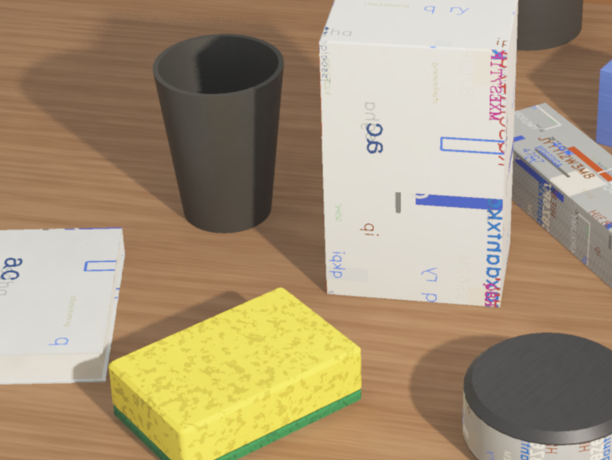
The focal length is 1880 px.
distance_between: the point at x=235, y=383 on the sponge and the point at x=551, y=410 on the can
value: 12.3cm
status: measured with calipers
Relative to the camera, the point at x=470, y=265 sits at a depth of 80.6cm.
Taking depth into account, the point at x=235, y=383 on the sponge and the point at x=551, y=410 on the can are 12.3cm apart.
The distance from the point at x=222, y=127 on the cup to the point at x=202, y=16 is 23.9cm.
